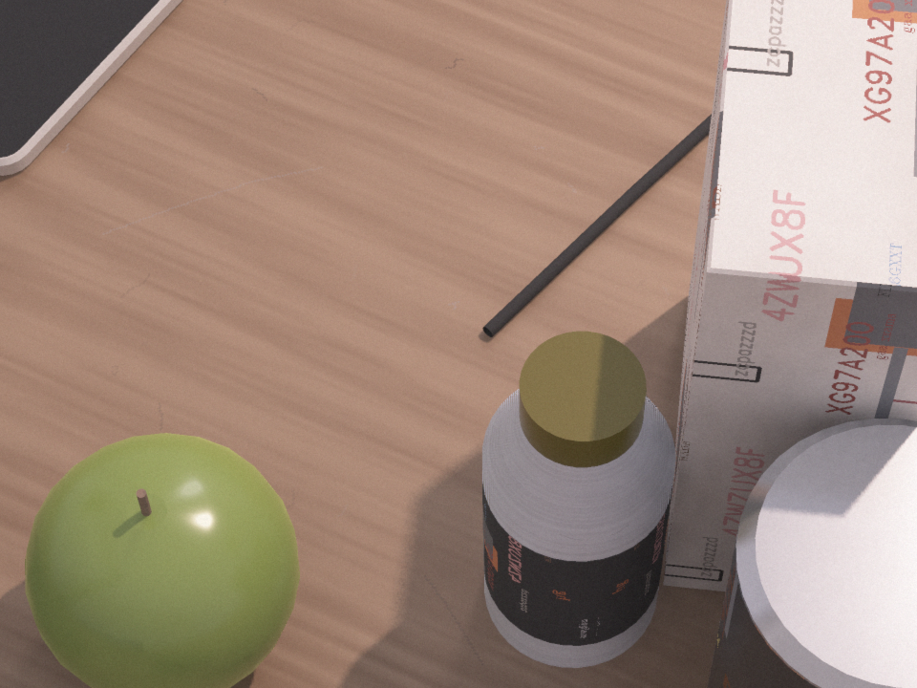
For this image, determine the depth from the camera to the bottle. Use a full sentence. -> Measured from the camera, the bottle is 557 mm away.
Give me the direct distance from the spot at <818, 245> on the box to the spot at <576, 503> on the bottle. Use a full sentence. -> Taking depth into account, the spot at <818, 245> on the box and the spot at <576, 503> on the bottle are 93 mm apart.
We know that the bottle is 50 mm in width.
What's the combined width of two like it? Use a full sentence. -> Going by the figure you gave, it's 100 mm.
